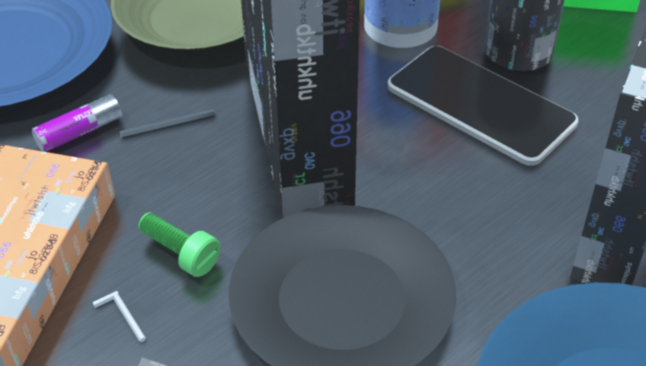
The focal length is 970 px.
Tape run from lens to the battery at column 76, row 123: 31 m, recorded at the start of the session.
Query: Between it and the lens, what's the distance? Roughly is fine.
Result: 31 m can't be right. It looks like about 31 inches.
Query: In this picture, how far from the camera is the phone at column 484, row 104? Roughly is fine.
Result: ~32 inches
